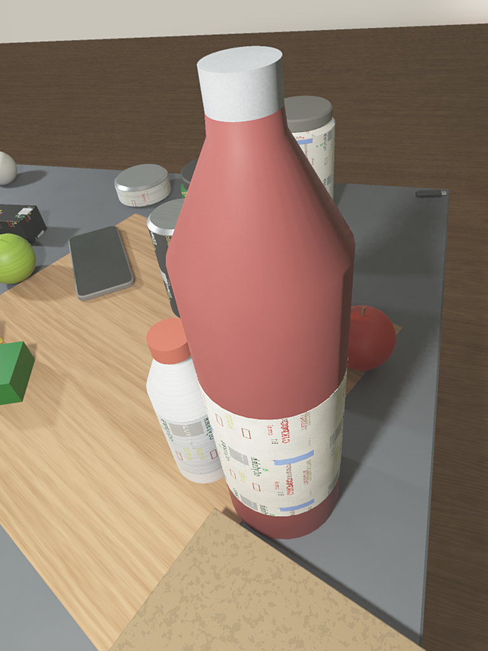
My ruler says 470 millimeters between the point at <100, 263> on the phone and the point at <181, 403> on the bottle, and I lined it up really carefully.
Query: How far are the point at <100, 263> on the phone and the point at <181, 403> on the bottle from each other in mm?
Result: 470 millimeters
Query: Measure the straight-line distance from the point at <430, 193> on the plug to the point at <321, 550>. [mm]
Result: ~662 millimeters
